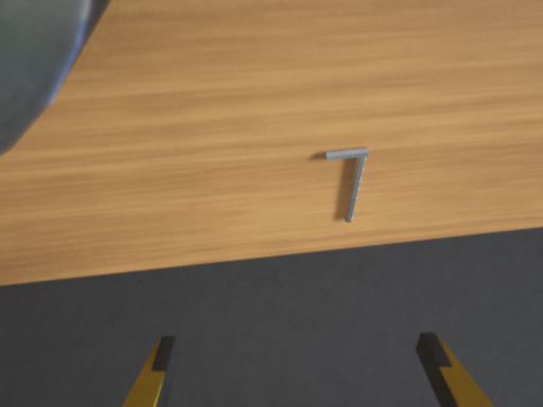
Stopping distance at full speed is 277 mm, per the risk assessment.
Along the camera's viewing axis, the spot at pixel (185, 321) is 469 mm out.
